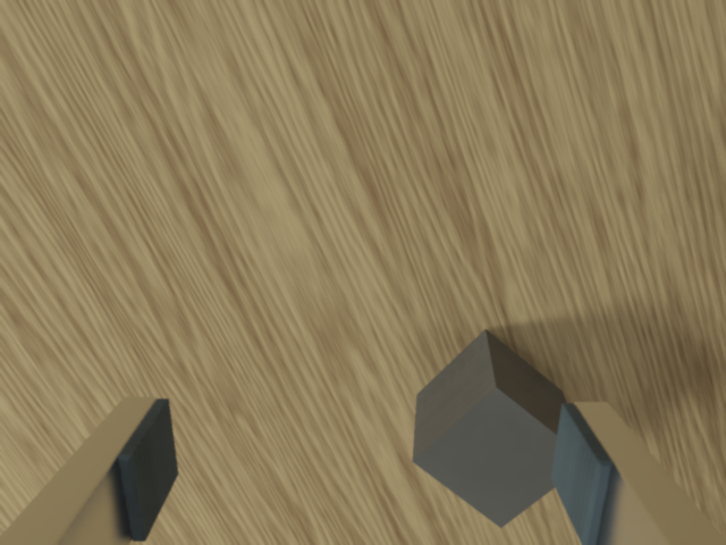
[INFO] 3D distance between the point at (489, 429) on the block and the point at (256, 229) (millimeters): 101
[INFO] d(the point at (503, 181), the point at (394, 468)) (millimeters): 122
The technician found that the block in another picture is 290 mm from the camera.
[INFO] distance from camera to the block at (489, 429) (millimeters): 158
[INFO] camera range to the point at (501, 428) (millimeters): 157
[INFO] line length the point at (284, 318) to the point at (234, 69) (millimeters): 87
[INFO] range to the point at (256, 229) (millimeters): 186
